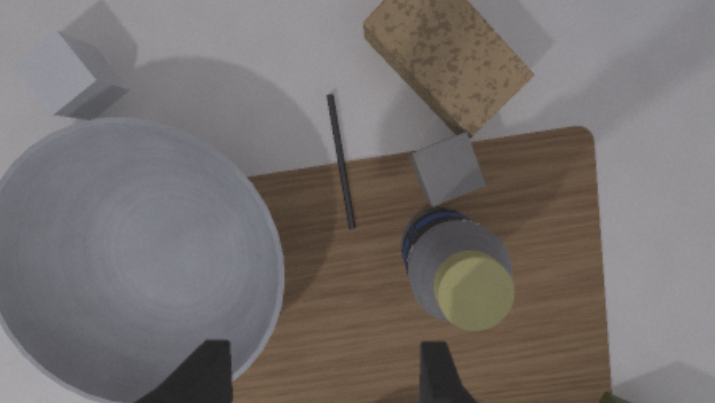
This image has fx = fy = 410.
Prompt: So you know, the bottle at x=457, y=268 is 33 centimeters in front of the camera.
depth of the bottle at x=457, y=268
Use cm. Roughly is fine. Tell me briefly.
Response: The answer is 33 centimeters.

